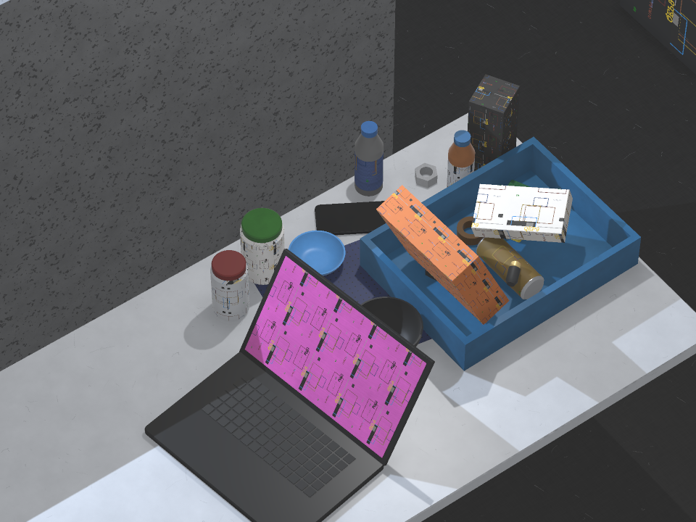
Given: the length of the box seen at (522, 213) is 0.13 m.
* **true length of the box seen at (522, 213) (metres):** 0.13
